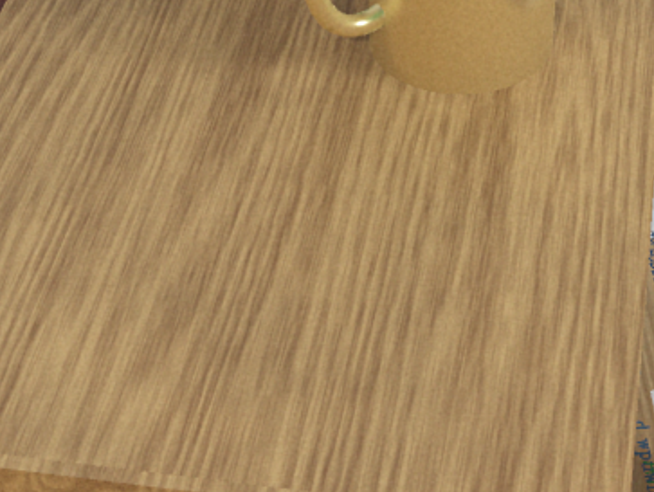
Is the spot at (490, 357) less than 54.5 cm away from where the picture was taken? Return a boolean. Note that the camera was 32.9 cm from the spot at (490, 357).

true

